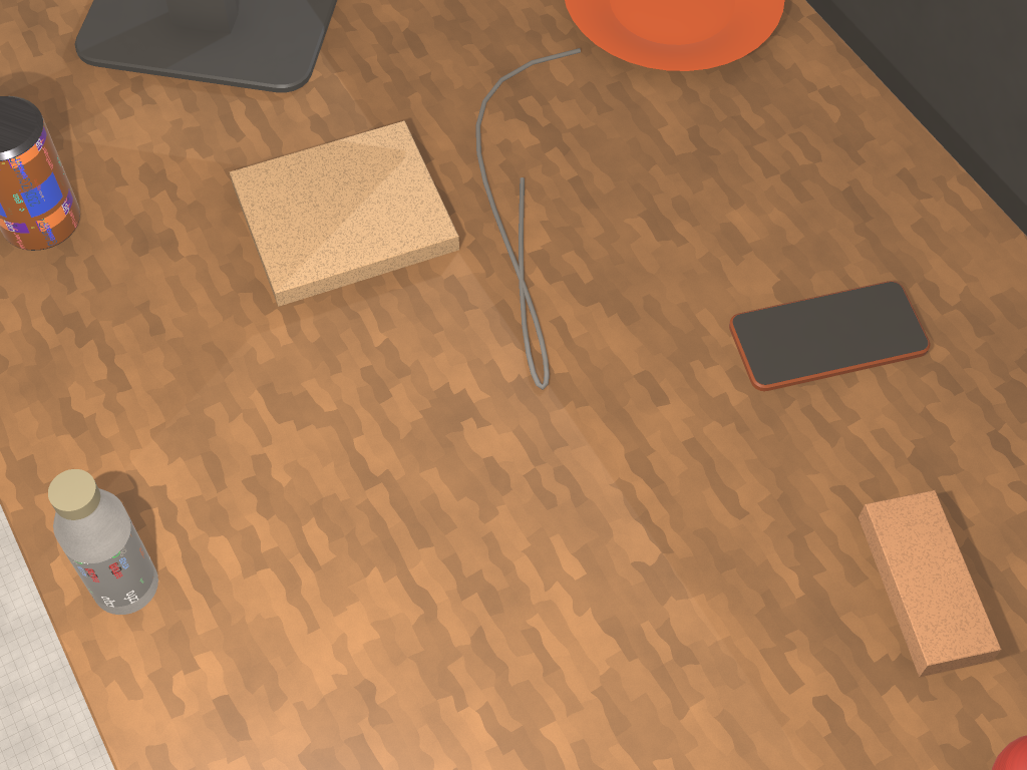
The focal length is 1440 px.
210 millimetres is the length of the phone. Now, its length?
210 millimetres
